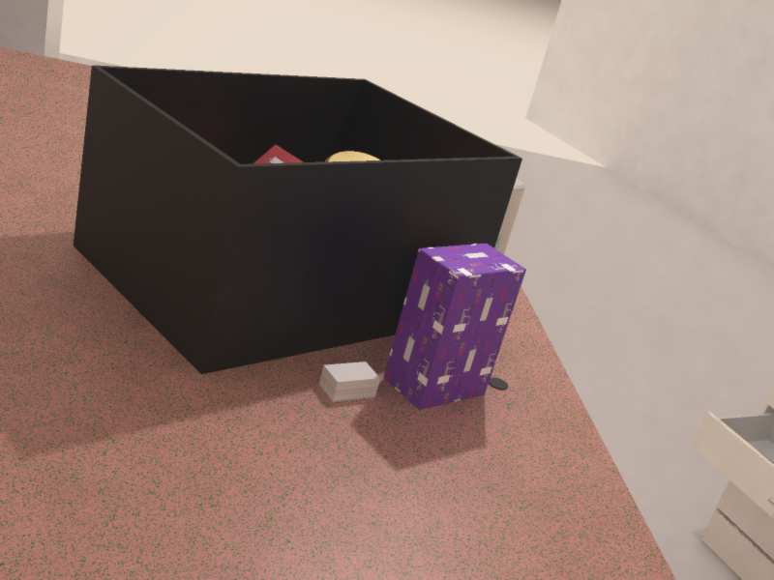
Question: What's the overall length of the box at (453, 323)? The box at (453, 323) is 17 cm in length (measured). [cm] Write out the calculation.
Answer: Physical span ≈ 17.0 cm, as given
So the length is 17.0 cm.
